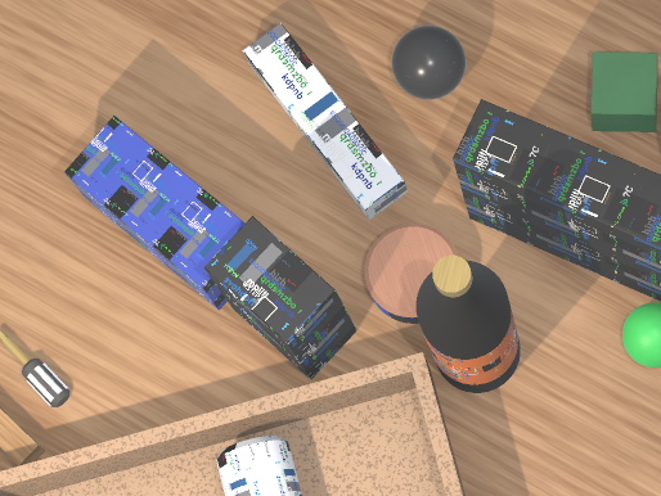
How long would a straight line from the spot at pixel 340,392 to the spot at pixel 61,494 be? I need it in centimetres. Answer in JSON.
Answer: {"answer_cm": 28}
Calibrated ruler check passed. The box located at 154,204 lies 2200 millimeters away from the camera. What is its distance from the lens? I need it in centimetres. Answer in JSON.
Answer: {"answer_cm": 220}
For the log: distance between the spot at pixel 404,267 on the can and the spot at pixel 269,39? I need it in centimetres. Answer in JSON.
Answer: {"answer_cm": 22}
